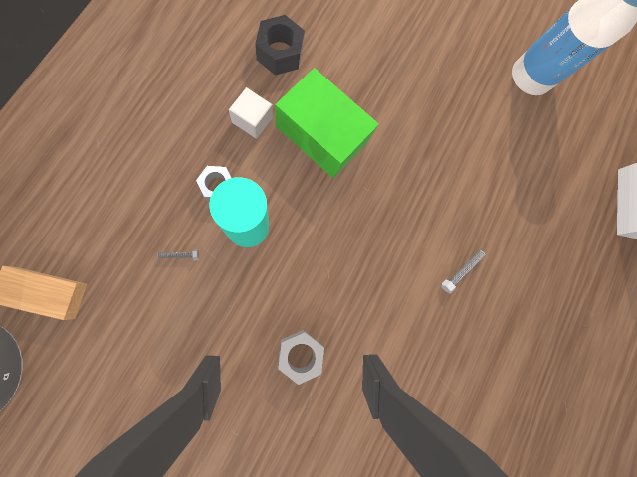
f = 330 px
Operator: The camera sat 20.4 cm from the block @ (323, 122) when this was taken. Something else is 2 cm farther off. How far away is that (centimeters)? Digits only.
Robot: 22.4
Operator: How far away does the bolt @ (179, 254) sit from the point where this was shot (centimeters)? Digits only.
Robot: 20.1
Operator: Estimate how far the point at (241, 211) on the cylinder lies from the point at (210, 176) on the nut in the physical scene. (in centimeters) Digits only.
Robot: 6.6
